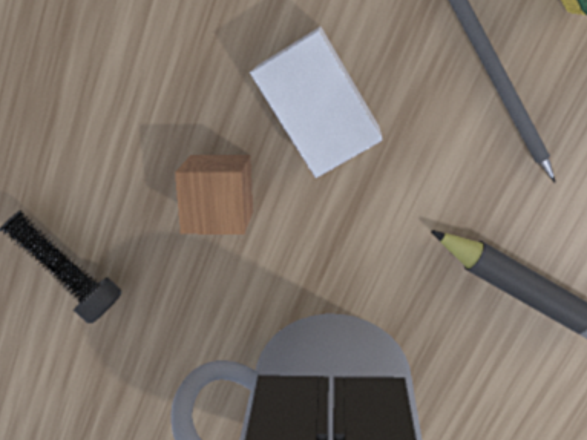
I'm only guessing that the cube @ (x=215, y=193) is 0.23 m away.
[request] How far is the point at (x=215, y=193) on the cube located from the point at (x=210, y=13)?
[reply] approximately 0.088 m
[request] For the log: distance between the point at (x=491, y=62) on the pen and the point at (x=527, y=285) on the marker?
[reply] approximately 0.116 m
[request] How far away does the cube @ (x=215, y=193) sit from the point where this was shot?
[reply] approximately 0.306 m
